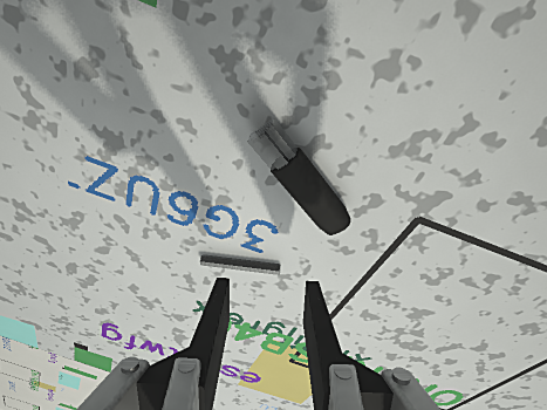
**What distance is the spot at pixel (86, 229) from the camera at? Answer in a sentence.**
I'd say 18 centimetres.

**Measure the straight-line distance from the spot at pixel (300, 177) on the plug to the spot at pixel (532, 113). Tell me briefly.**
Somewhere around 8 centimetres.

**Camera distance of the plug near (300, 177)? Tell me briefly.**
Depth: 13 centimetres.

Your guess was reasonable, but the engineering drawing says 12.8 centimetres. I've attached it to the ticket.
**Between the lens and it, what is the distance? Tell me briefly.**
According to the information above, 12.8 centimetres.

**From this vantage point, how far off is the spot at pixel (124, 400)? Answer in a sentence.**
It's 8.1 centimetres away.

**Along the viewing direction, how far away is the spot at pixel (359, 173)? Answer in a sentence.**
The depth is 13.7 centimetres.

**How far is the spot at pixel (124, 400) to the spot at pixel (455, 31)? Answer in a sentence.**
It comes to 13.5 centimetres.

